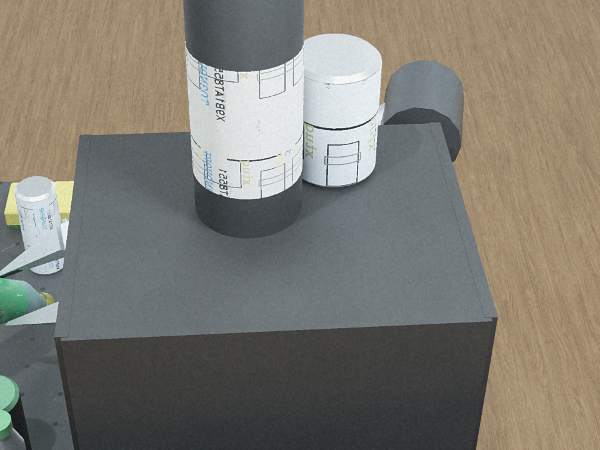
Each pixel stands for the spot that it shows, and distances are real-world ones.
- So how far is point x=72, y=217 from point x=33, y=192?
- I get 57.7 cm.
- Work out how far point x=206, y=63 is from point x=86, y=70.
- Around 289.4 cm.
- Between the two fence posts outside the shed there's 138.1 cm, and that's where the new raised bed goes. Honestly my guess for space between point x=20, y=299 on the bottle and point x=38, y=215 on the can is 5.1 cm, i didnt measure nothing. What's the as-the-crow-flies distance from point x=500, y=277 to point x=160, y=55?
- Roughly 141.8 cm in a straight line.
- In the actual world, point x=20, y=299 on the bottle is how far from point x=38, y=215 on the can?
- Looks like 17.6 cm.
